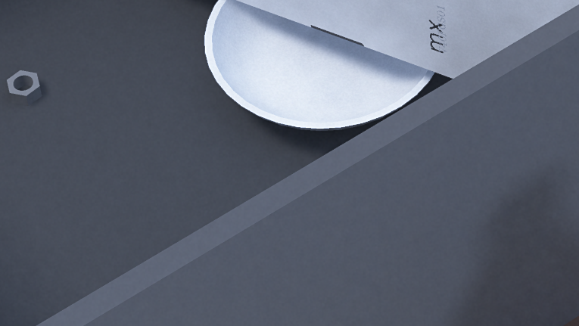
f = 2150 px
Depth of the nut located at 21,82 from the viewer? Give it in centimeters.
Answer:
89.9 centimetres
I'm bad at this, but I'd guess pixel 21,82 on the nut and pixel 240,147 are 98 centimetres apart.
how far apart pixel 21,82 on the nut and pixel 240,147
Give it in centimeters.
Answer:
10 centimetres
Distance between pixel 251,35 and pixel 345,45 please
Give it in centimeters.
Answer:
4 centimetres
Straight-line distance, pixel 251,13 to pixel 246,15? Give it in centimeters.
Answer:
0.3 centimetres
